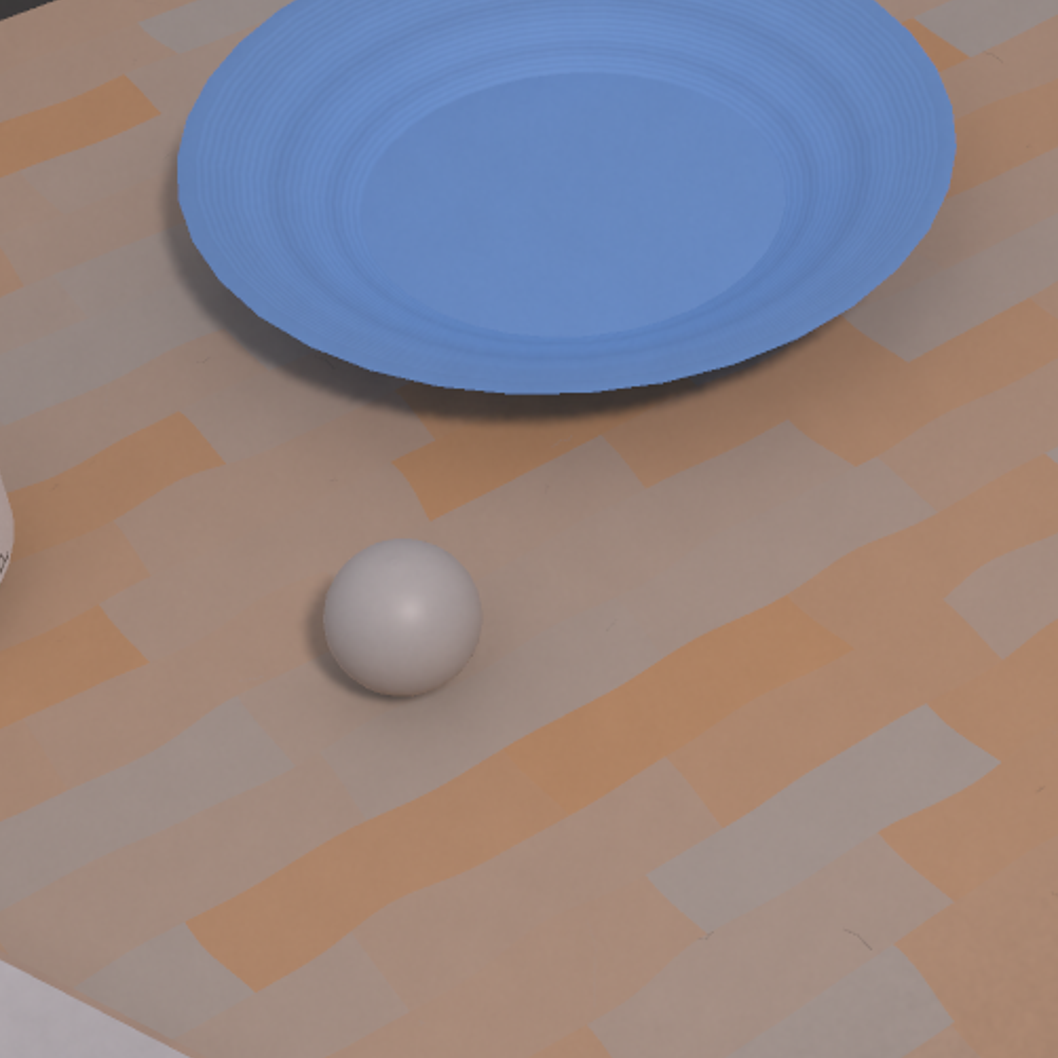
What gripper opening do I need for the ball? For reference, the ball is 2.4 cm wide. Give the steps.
True span ≈ 2.4 cm (given)
There's nothing to calculate: the width is 2.4 cm.
